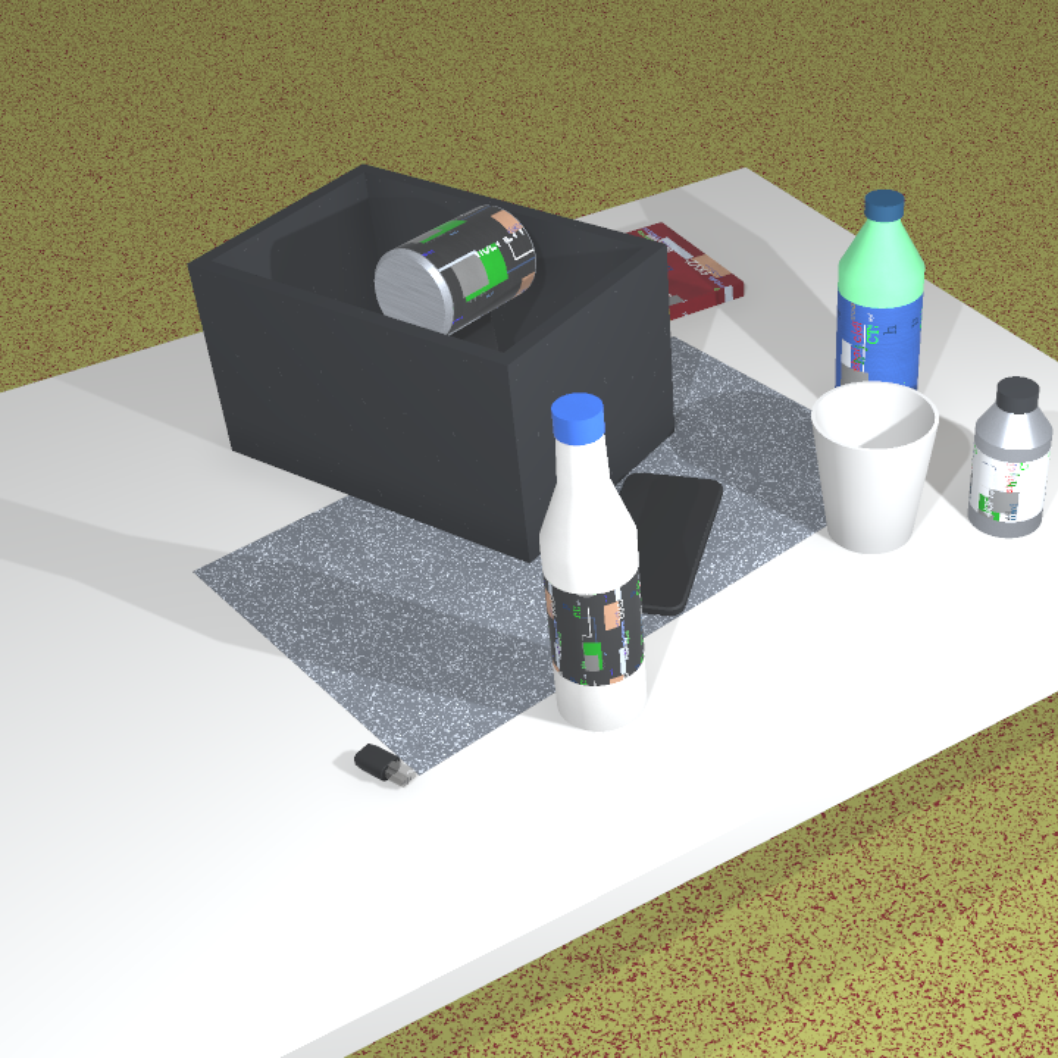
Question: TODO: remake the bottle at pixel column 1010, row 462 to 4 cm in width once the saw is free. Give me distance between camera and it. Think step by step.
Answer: Real span: about 5.4 cm
Edge pixels: (972, 453), (1048, 460)
Span in pixels = sqrt((1048 - 972)^2 + (460 - 453)^2) = 76 px
Focal length: about 1640 px
Depth = focal length * real span / span in pixels = 1640 * 5.4 / 76 = 116.5 cm
